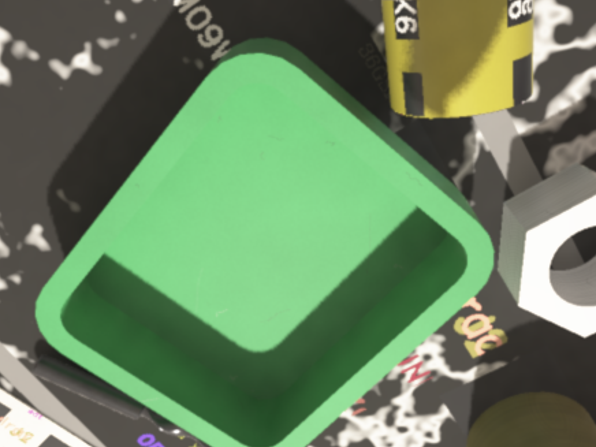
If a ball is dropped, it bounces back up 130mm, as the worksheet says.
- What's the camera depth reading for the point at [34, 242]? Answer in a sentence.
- The point at [34, 242] has a depth from the camera of 183mm.
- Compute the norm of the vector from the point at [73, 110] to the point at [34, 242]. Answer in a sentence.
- The vector from the point at [73, 110] to the point at [34, 242] has a length of 44mm.
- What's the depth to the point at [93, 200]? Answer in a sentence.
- Seen from the camera, the point at [93, 200] lies at a depth of 177mm.
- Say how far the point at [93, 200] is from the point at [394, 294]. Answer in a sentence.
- Going straight from the point at [93, 200] to the point at [394, 294] covers 92mm.
